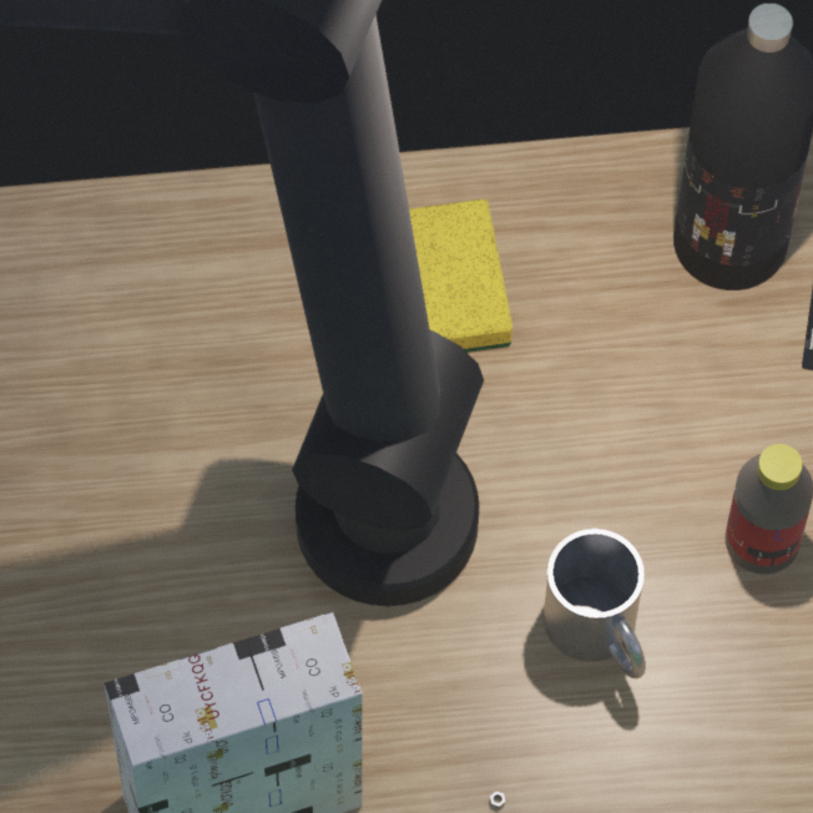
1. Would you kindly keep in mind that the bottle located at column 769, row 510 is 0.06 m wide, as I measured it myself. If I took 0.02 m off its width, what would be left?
0.04 m
